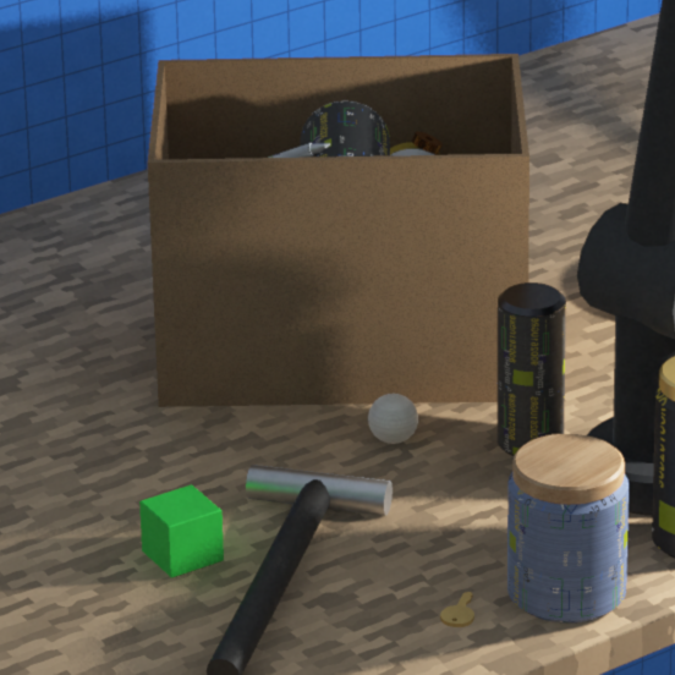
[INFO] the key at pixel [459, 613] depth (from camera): 2.7 m
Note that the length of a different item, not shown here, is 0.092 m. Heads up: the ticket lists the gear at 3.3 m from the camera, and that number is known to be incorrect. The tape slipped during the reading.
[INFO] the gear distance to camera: 3 m
